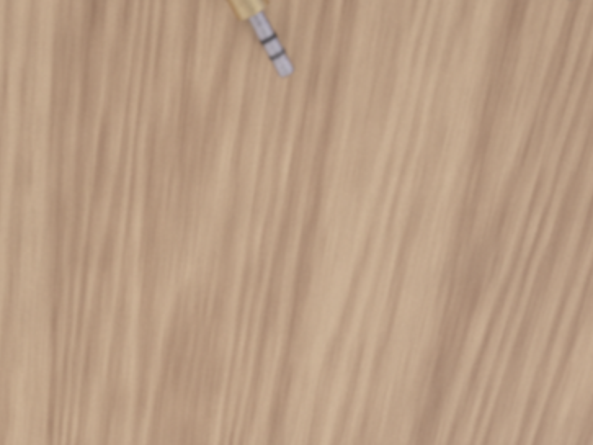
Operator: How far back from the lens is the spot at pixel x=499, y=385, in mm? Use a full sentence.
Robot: The scene depth at the spot at pixel x=499, y=385 is 211 mm.
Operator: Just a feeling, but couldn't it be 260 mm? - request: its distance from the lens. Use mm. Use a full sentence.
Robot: The camera is separated from the spot at pixel x=499, y=385 by 211 mm.
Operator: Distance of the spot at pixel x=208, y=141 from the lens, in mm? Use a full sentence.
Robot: The distance between the lens and the spot at pixel x=208, y=141 is 182 mm.
